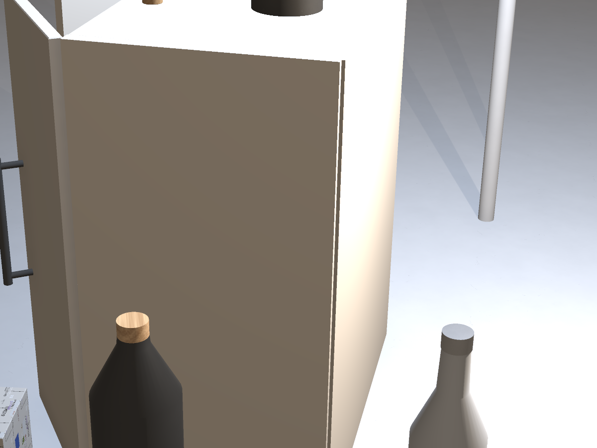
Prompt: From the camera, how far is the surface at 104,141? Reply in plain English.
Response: It's 1098 mm away.

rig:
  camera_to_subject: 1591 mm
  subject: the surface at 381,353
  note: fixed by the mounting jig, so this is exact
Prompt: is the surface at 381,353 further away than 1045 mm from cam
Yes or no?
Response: Yes

